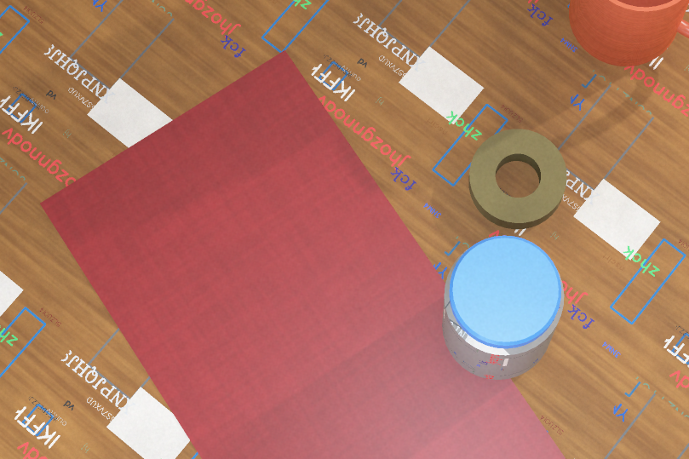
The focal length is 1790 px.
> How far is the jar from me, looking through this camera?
1.116 m from the camera.
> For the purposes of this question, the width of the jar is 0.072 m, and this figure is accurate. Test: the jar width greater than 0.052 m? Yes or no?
yes
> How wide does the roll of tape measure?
0.065 m
